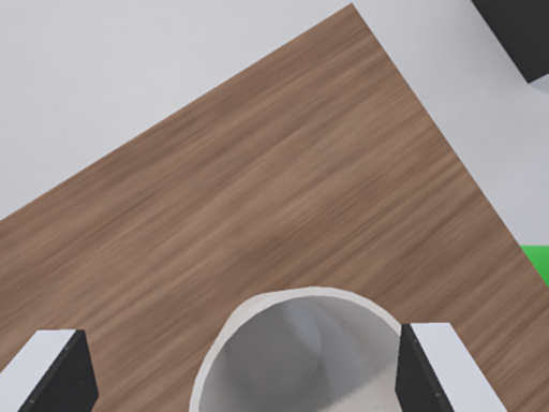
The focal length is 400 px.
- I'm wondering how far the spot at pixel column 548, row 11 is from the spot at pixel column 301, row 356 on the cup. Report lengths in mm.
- About 1285 mm
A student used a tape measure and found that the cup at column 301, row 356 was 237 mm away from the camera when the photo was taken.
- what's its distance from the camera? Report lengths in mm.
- 237 mm
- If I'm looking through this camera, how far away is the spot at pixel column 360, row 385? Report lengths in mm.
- About 193 mm
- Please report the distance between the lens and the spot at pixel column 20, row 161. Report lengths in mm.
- About 1024 mm
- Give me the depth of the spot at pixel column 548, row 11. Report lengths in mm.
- About 1100 mm
